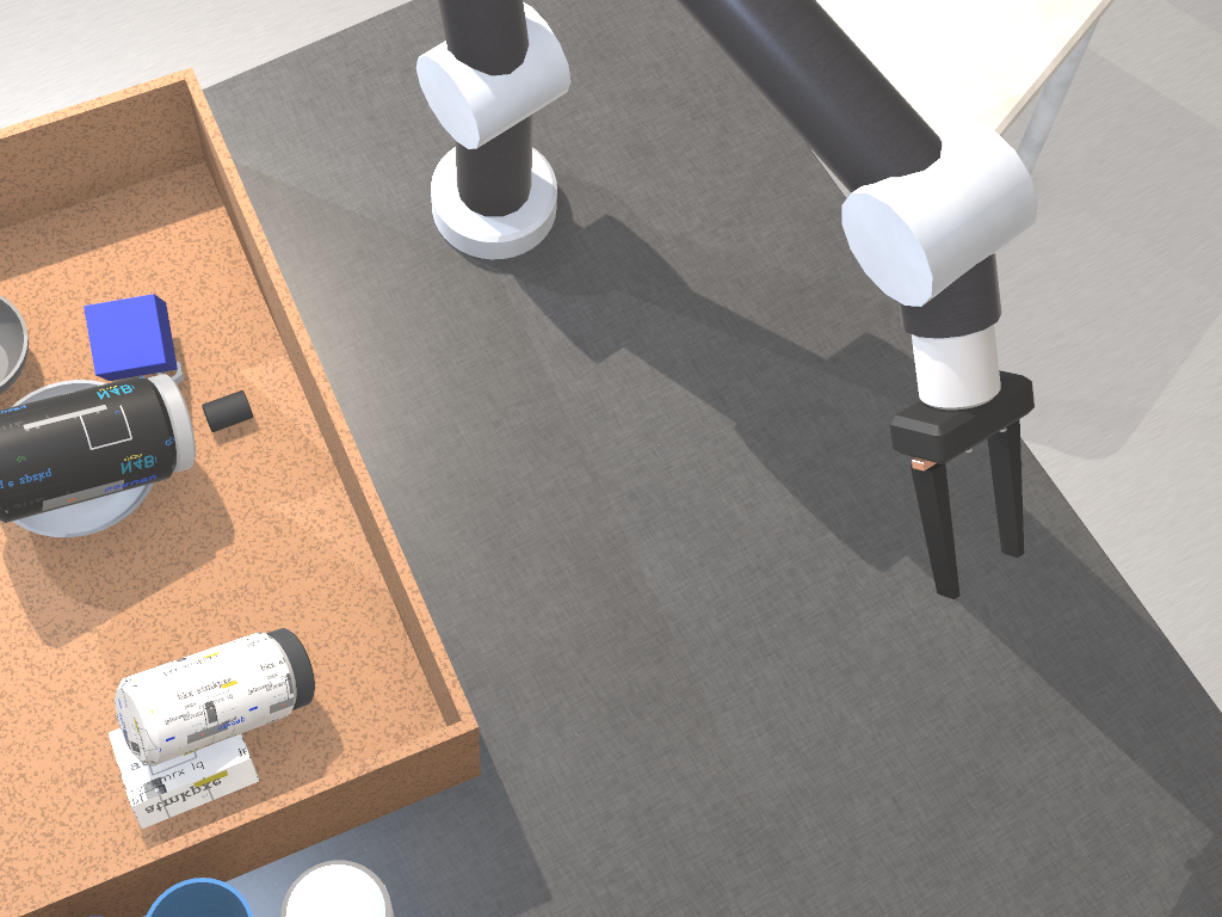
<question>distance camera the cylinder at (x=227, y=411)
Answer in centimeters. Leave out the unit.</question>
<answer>154</answer>
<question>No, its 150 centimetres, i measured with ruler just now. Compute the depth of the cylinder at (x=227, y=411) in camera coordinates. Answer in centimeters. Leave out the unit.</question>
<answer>150</answer>
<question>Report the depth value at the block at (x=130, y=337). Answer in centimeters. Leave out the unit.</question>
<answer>147</answer>
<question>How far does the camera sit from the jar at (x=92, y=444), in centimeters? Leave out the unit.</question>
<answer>138</answer>
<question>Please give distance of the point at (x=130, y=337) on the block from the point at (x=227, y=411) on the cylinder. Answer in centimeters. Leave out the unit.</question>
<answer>9</answer>
